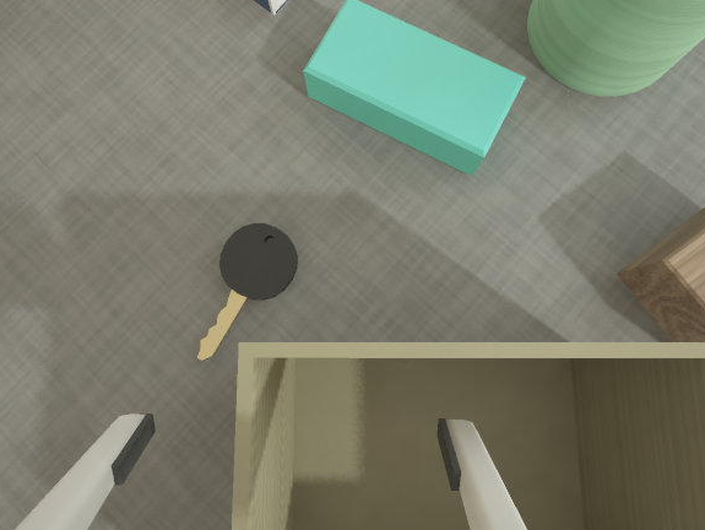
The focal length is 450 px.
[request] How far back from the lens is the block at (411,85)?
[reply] 14.9 cm
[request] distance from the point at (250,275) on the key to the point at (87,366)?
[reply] 6.4 cm
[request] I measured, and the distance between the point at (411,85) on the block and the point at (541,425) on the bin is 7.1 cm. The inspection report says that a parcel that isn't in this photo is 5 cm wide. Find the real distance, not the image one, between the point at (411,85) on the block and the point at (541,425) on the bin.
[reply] 7.1 cm
